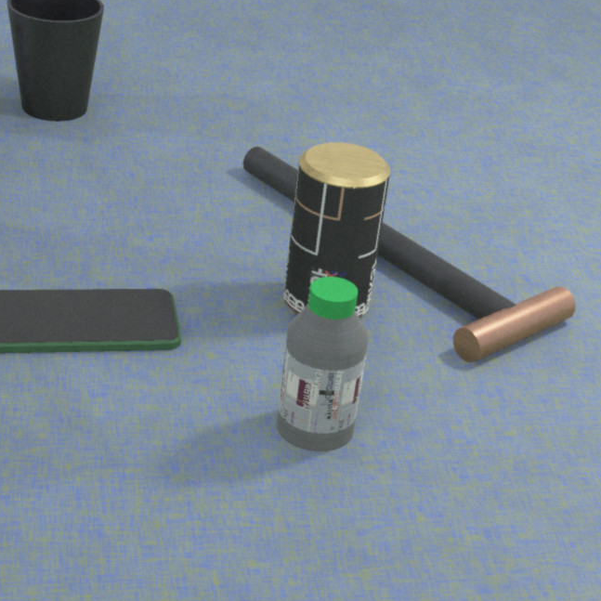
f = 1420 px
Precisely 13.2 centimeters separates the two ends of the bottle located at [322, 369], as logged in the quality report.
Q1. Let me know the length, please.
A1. 13.2 centimeters end to end.

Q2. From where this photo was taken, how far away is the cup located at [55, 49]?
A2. That's 140.5 centimeters.

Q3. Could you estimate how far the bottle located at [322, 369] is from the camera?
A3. That's 101.3 centimeters.

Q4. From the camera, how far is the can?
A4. Depth: 114 centimeters.

